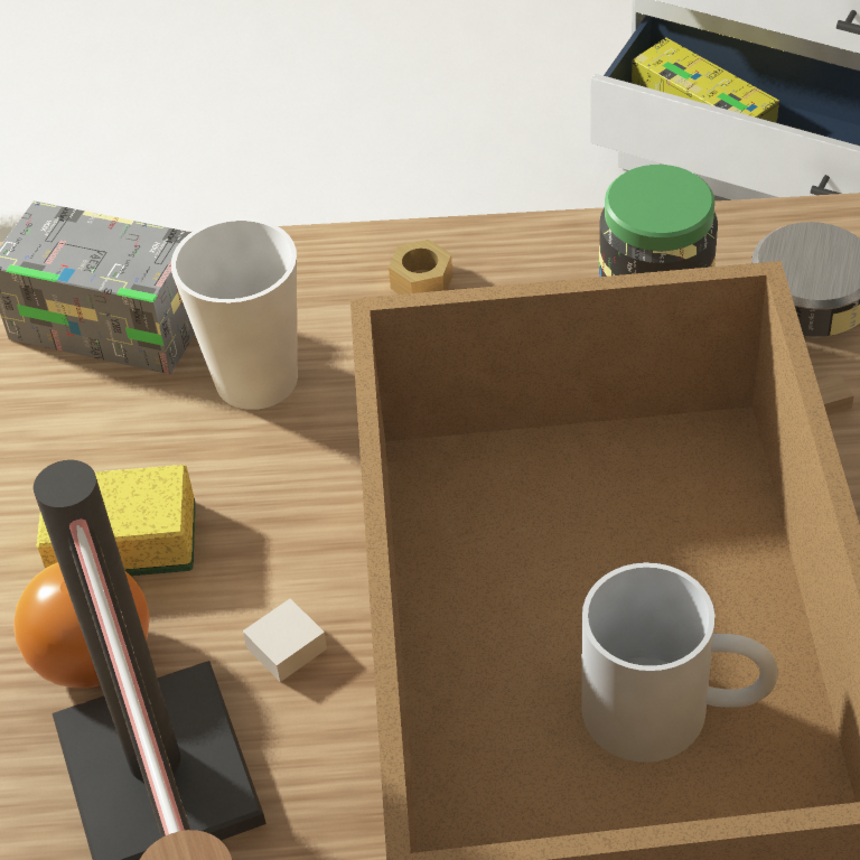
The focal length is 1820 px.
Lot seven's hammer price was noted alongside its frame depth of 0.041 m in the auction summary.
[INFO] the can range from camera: 1.214 m
